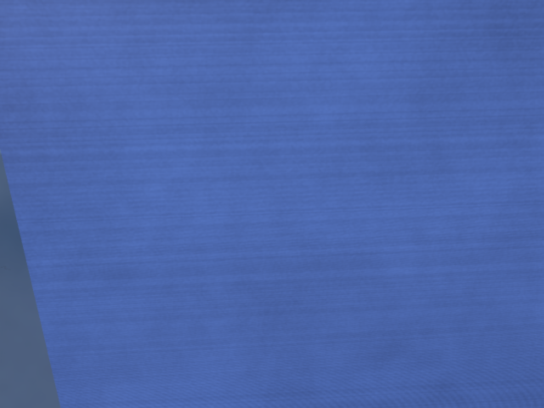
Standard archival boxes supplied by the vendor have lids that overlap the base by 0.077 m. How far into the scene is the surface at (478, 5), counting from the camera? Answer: Roughly 0.15 m.
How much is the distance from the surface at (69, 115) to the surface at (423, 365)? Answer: Roughly 0.12 m.
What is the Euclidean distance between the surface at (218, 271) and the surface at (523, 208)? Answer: Roughly 0.08 m.
